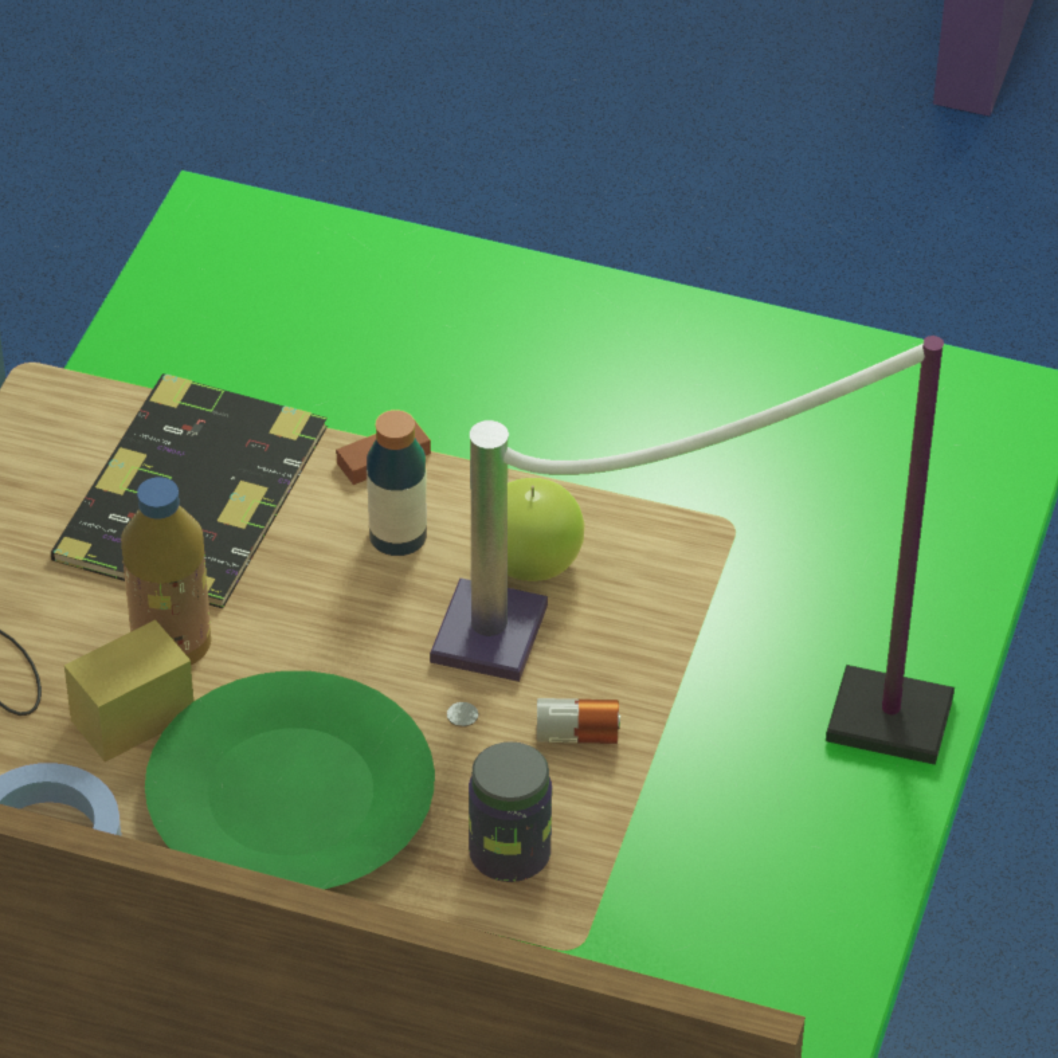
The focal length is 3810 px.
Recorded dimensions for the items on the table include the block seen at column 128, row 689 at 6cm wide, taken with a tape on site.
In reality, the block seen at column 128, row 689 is 6cm wide.
